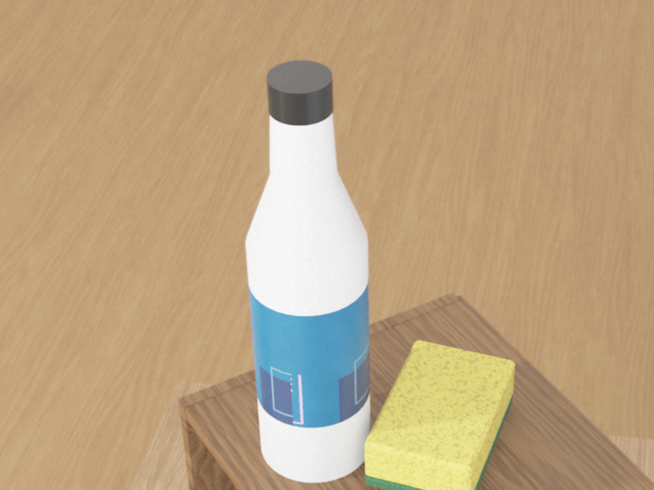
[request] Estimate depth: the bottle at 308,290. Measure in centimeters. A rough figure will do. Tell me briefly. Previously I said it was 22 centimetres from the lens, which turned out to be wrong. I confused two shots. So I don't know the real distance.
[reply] 70 centimetres or so.
